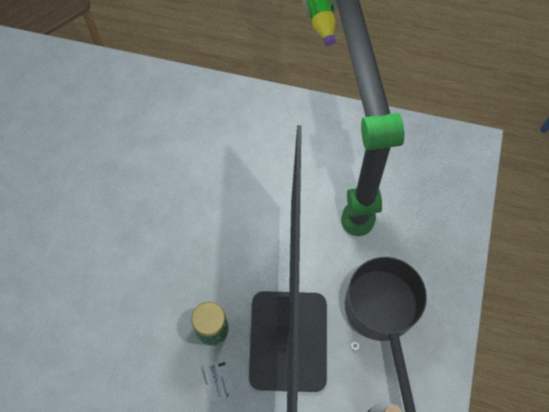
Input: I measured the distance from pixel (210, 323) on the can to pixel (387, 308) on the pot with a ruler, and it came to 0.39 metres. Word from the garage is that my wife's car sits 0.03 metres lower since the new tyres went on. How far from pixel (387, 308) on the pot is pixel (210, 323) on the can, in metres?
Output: 0.39 metres
